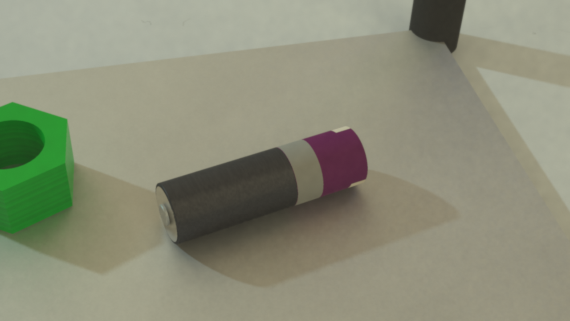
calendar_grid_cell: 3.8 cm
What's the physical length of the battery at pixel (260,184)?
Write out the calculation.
Distance ≈ 30.7 cm
Edges: (161, 216), (364, 149)
Size in the image = √((364 − 161)² + (216 − 149)²) = 214 px
Focal length ≈ 930 px
Real size = distance × size in the image / focal length = 30.7 × 214 / 930 = 7.1 cm
